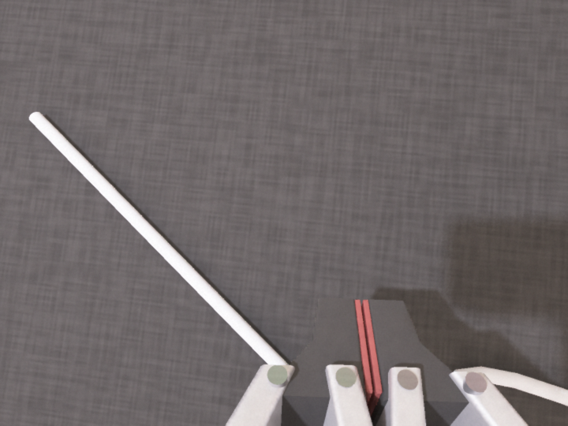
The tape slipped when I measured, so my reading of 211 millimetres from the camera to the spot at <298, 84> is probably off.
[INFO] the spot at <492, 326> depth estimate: 147 millimetres.
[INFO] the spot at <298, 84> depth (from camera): 162 millimetres.
